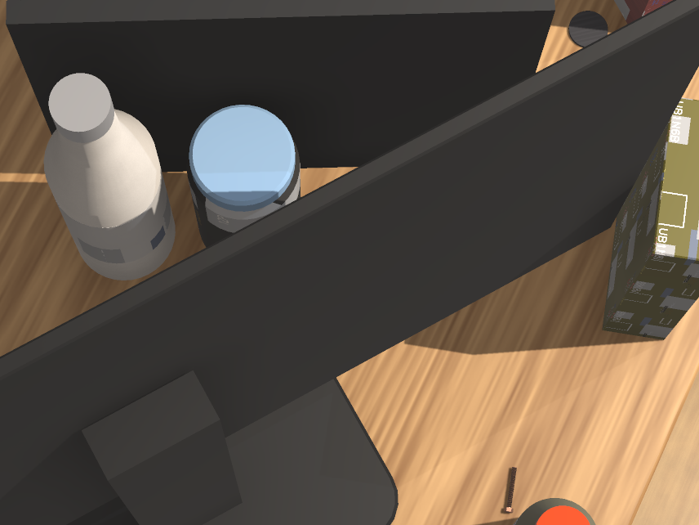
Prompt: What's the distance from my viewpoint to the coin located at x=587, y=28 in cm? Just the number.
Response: 118.2

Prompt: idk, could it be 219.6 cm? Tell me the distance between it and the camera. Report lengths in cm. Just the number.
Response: 118.2

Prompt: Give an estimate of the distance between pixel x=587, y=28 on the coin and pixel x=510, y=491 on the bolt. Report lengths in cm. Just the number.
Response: 29.1

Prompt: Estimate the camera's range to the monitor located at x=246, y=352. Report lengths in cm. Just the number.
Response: 87.2

